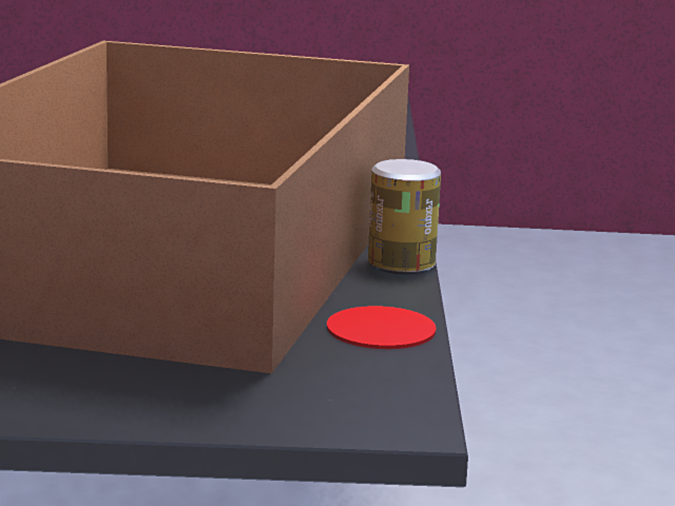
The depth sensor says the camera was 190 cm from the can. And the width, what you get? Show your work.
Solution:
Depth = 190.0 cm (as stated)
Edges: (370, 215), (438, 218)
Size in the image = sqrt((438 - 370)^2 + (218 - 215)^2) = 68 px
Focal length ≈ 1480 px
Real size = depth * size in the image / focal length = 190.0 * 68 / 1480 = 8.7 cm
